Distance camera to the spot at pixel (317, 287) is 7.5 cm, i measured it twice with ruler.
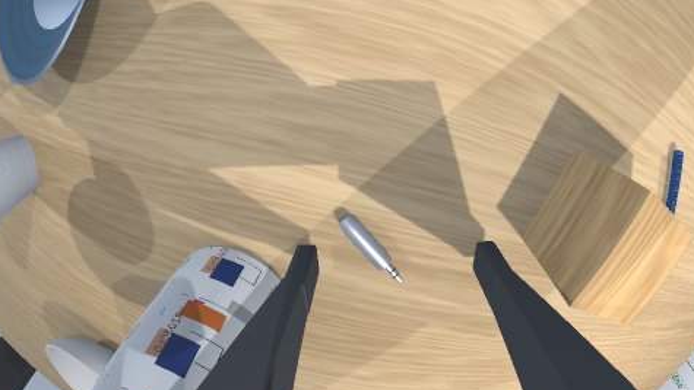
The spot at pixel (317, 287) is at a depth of 7.5 cm.
